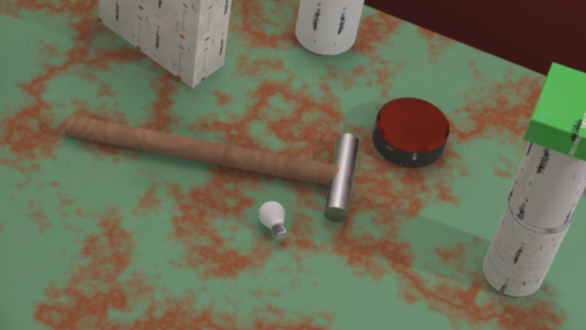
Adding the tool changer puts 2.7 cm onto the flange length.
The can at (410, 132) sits 156 cm from the camera.
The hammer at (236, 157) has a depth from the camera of 154 cm.
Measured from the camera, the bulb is 149 cm away.
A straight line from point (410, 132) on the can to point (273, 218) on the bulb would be 20 cm long.
